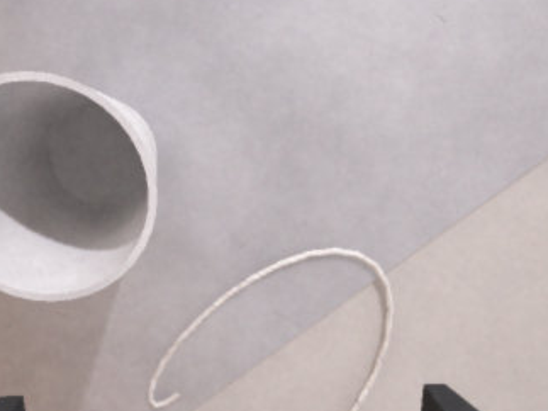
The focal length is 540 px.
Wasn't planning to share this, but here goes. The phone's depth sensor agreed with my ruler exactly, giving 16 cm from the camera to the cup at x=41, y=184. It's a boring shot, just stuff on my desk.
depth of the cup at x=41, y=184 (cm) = 16
